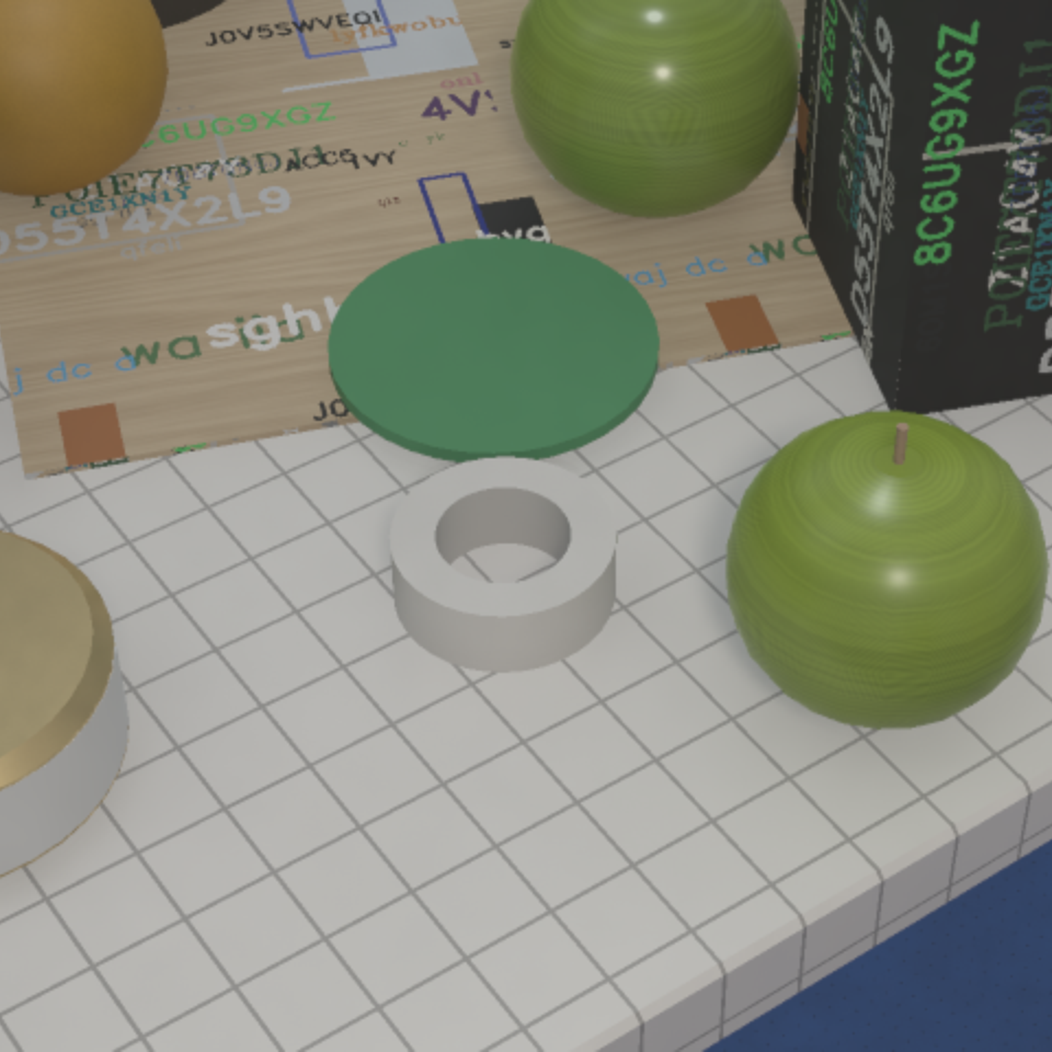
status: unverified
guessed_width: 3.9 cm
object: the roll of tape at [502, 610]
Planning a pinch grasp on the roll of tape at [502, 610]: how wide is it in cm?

Close to 5.1 cm.

